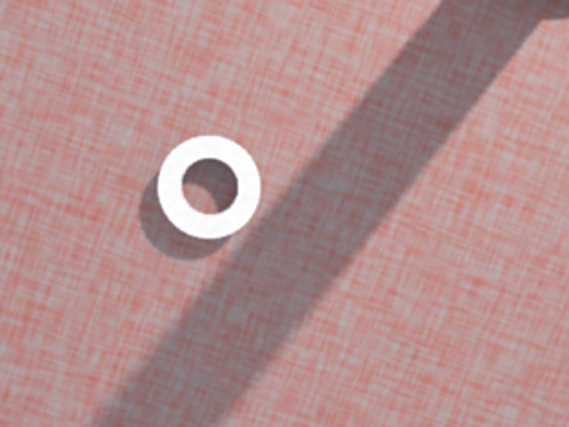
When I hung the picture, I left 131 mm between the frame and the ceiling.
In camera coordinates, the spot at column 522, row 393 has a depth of 418 mm.
